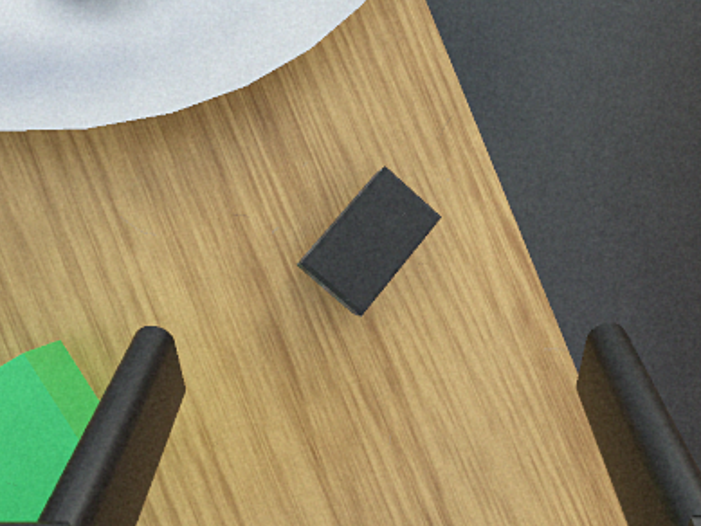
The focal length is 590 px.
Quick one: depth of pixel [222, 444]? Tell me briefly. I'd say 18.7 centimeters.
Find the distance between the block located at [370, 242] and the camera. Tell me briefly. Close to 18.1 centimeters.
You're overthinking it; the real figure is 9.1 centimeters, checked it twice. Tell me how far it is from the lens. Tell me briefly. The camera is 9.1 centimeters from the block located at [370, 242].
